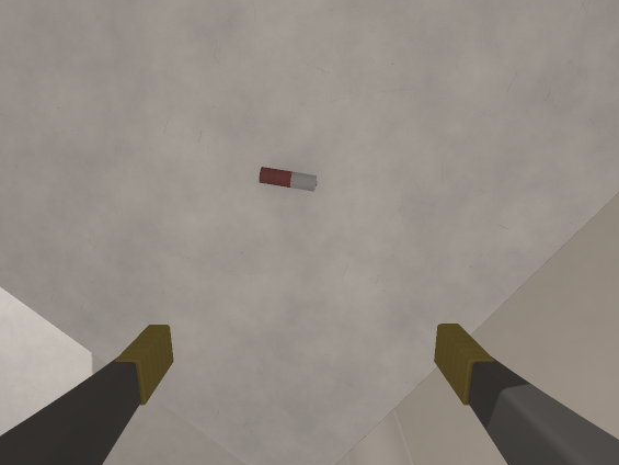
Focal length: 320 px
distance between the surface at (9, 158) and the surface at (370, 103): 0.341 m
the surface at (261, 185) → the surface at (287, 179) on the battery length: 0.03 m
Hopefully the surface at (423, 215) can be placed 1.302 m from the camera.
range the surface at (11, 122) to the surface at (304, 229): 0.29 m
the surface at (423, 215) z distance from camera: 0.296 m
